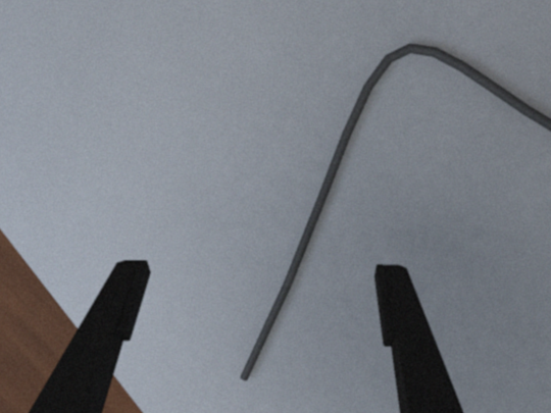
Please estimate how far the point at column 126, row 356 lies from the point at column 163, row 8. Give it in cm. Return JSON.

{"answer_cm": 17}

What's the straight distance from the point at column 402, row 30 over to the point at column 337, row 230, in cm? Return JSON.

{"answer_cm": 8.8}

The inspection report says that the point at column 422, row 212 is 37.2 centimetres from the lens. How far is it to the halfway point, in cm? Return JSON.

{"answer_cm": 18.6}

